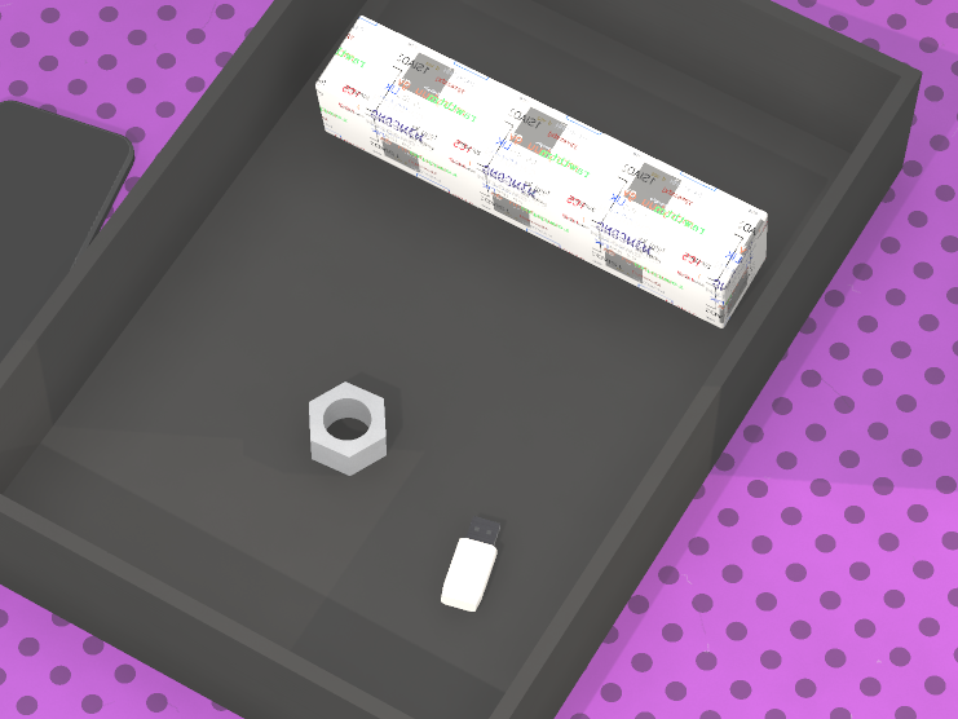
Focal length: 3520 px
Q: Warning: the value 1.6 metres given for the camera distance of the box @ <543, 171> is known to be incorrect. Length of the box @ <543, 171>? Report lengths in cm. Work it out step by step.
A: Depth ~ 153.9 cm
Endpoints: (328, 64), (754, 275)
Size in pixels = sqrt((754 - 328)**2 + (275 - 64)**2) = 475 px
Real size = depth * size in pixels / focal length = 153.9 * 475 / 3520 = 20.8 cm
